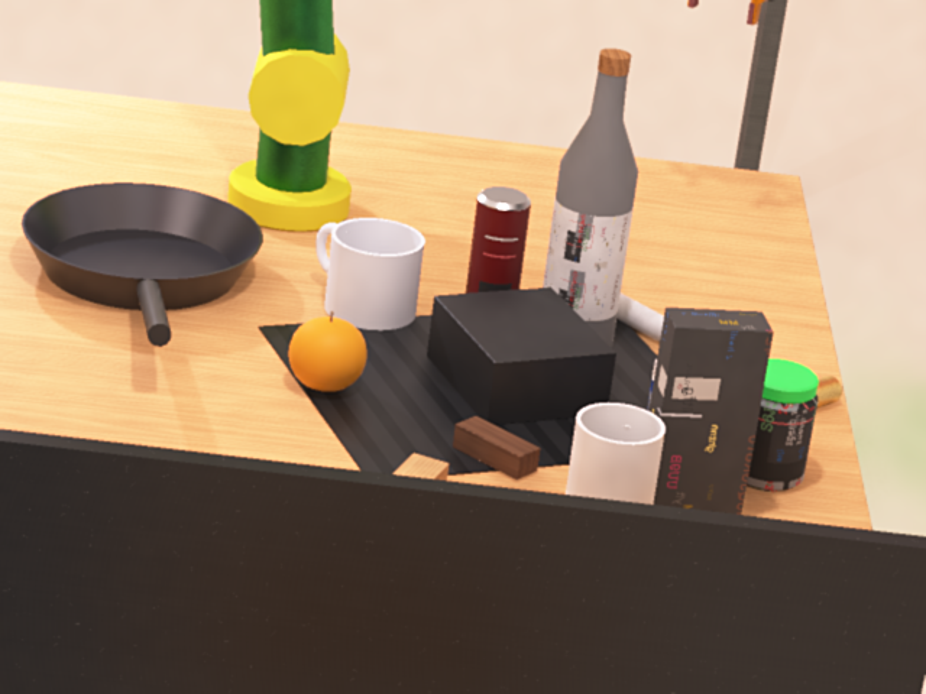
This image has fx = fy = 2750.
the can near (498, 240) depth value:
9ft
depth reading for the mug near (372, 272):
9ft
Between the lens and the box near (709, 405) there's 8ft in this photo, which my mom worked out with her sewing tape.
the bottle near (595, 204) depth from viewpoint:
9ft
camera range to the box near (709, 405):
8ft
